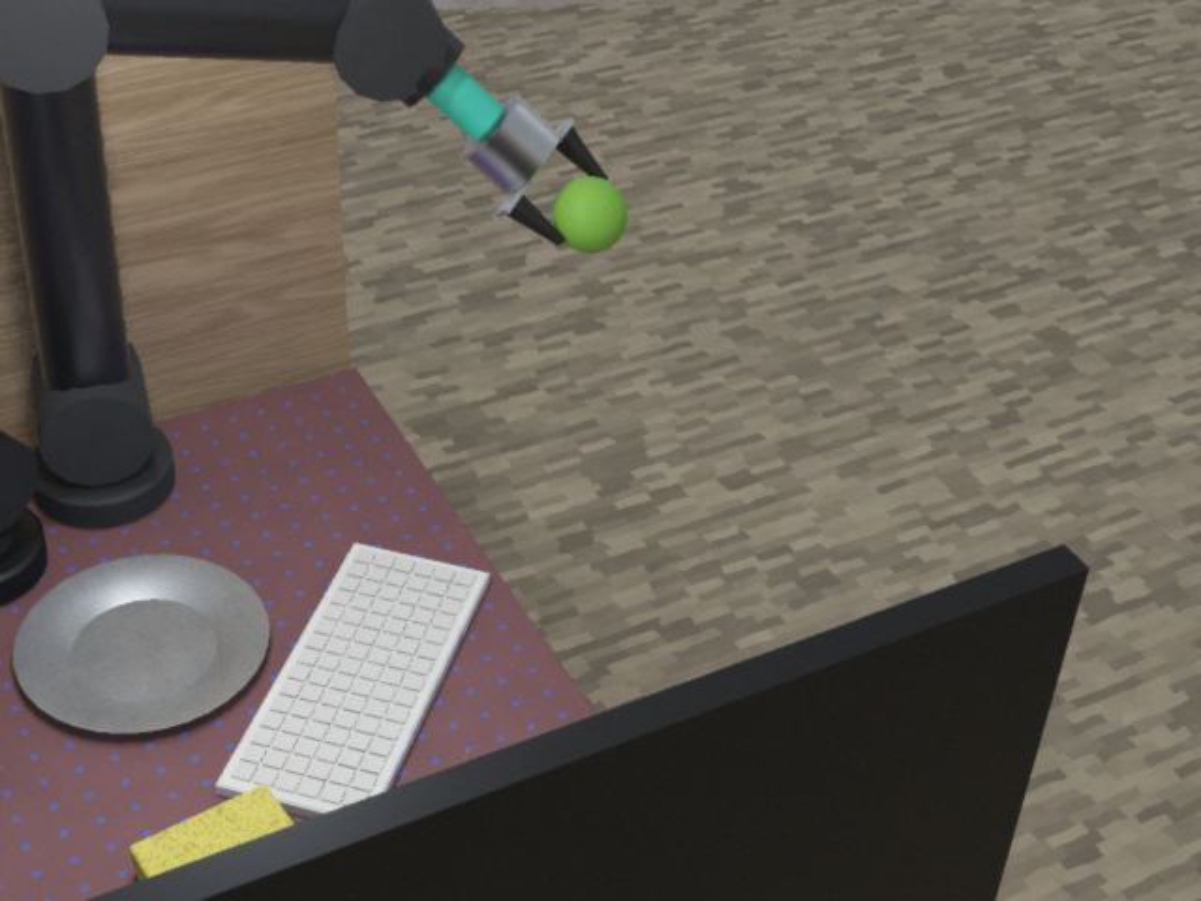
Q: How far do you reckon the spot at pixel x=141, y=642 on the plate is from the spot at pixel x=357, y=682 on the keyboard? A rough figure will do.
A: 0.2 m or so.
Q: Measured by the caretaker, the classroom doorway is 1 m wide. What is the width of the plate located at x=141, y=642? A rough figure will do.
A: About 0.2 m.
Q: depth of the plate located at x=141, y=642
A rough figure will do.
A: About 1.6 m from the camera.
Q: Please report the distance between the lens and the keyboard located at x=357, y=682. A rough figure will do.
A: About 1.6 m from the camera.
